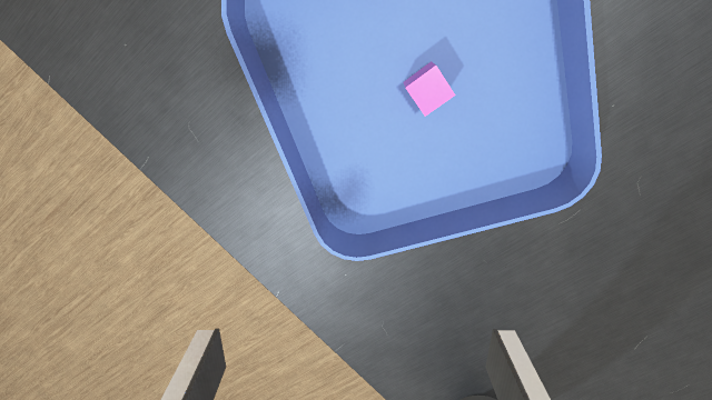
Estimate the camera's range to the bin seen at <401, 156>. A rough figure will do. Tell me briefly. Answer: Maybe 43 cm.
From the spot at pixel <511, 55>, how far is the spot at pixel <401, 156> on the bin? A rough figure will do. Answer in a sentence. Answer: It's about 15 cm.
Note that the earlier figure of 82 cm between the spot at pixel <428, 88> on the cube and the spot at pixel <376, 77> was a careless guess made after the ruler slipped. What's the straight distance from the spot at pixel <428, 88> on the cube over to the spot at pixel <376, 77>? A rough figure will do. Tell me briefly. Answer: Around 6 cm.
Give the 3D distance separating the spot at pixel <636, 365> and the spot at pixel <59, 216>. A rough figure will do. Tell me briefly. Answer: 151 cm
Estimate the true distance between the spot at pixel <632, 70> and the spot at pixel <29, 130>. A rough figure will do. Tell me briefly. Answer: Around 141 cm, point to point.
